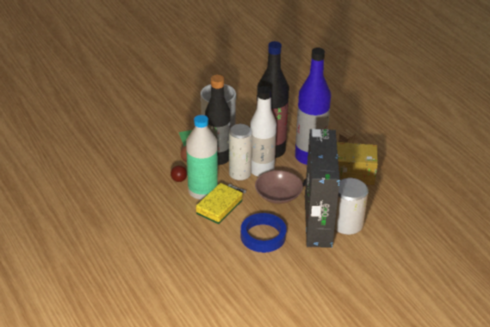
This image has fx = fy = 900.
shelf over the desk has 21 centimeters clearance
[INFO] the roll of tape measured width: 10 centimeters
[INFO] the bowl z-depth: 212 centimeters
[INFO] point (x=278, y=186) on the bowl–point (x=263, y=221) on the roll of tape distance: 13 centimeters
